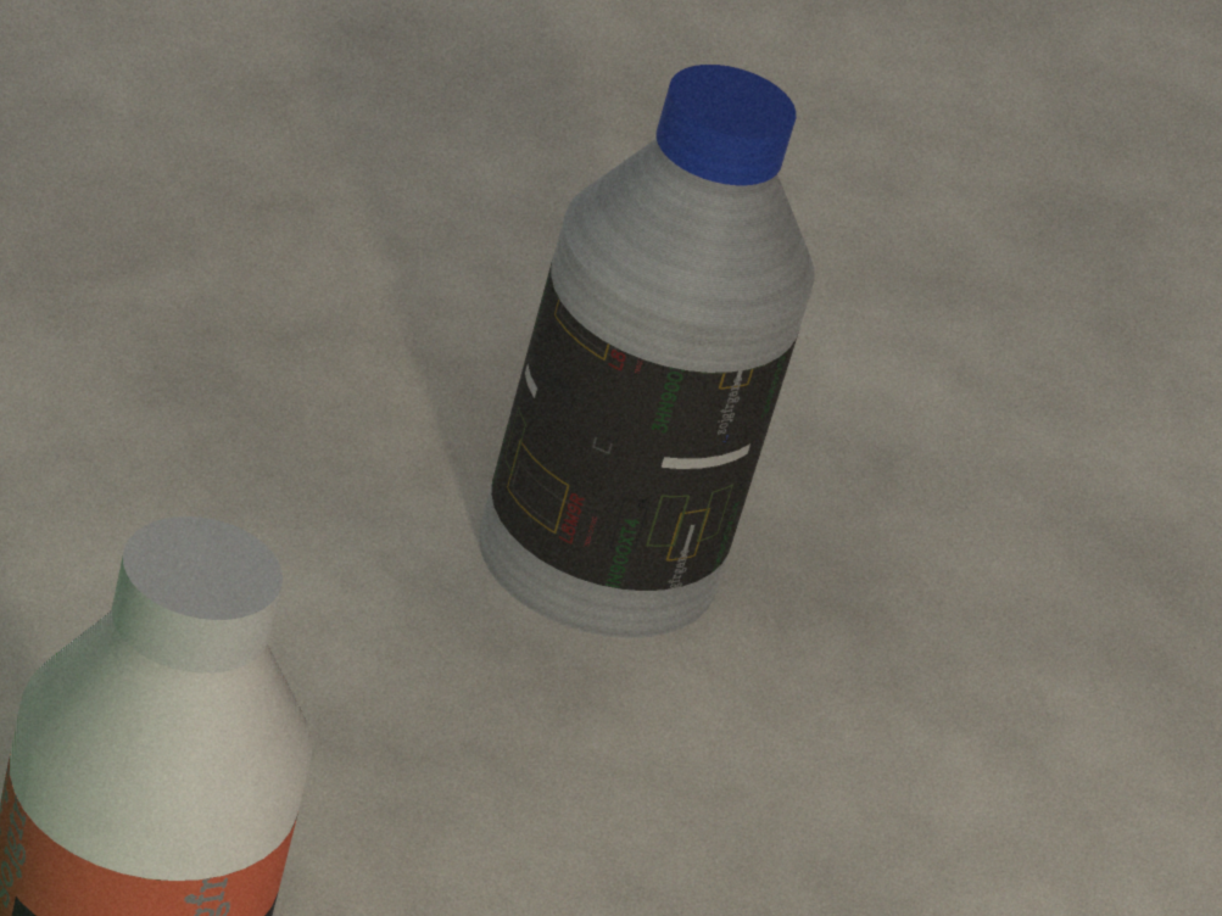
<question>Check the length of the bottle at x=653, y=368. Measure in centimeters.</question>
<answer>about 14.3 cm</answer>
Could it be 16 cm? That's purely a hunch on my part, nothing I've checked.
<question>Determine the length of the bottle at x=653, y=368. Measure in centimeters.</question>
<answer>about 14.3 cm</answer>
